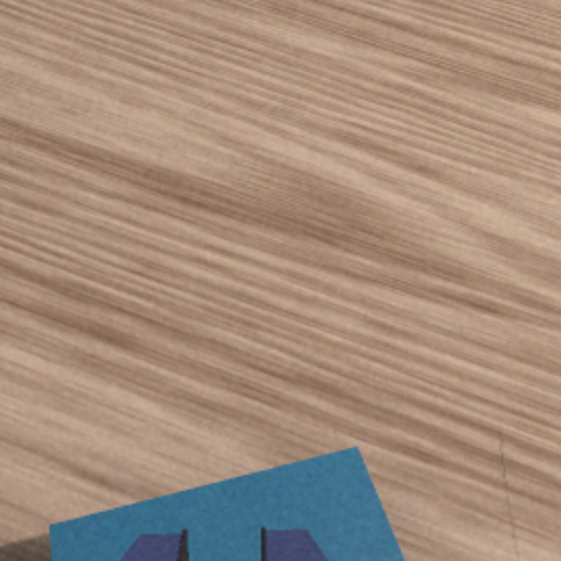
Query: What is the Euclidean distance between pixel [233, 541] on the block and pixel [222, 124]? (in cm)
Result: Estimated: 19.3 centimeters.
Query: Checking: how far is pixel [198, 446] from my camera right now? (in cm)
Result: Its depth is about 20 centimeters.
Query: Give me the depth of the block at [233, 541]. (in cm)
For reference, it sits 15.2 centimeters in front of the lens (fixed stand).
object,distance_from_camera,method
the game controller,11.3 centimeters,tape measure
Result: 15.2 centimeters from the camera.
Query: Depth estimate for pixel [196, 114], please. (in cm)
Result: The camera is 27.6 centimeters from pixel [196, 114].
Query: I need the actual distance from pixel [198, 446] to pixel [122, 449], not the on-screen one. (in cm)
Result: I get 2.1 centimeters.
